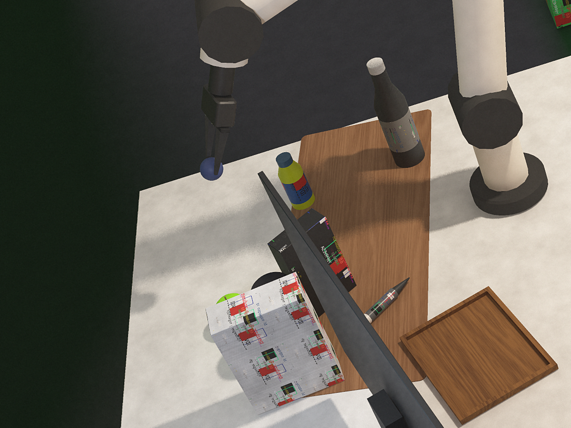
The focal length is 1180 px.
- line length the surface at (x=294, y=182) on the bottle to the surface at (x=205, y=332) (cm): 33
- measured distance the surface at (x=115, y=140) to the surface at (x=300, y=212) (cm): 194
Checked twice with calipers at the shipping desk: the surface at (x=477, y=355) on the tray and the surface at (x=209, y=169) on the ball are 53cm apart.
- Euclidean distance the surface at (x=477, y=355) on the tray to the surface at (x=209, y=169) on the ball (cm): 53
